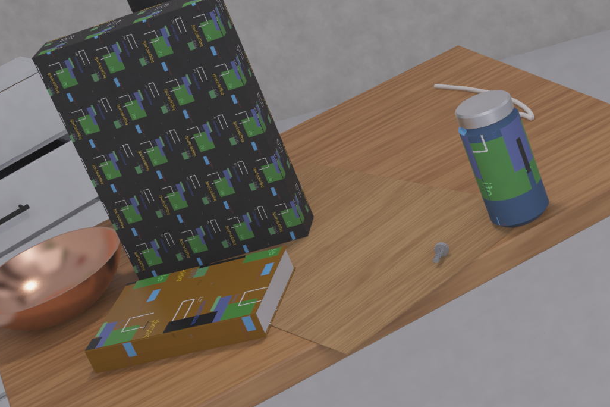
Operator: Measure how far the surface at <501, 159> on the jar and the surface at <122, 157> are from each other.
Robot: 43 cm
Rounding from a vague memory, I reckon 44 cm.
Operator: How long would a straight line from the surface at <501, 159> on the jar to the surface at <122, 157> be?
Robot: 43 cm
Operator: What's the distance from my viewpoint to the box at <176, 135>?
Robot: 147 cm
